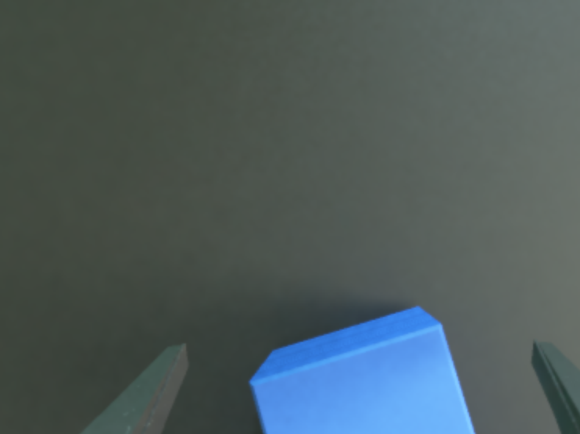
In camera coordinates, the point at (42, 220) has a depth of 247 mm.
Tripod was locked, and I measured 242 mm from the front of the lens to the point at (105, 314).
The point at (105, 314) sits 242 mm from the camera.
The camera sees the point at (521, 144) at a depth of 229 mm.
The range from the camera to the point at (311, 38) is 241 mm.
